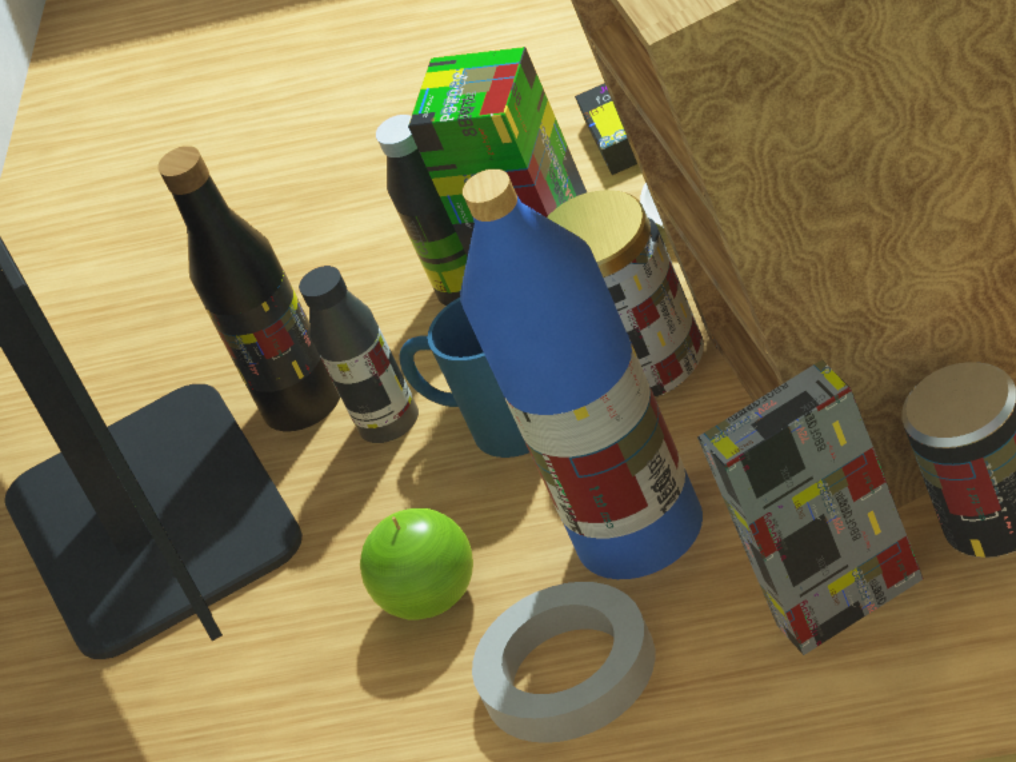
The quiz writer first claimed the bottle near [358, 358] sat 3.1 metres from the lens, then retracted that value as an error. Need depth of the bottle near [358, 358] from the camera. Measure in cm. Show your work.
True size ≈ 4.4 cm
Edges: (327, 367), (384, 339)
Size in pixels = √((384 − 327)² + (367 − 339)²) = 64 px
Focal length ≈ 4040 px
Depth = focal length × true size / size in pixels = 4040 × 4.4 / 64 = 277.8 cm
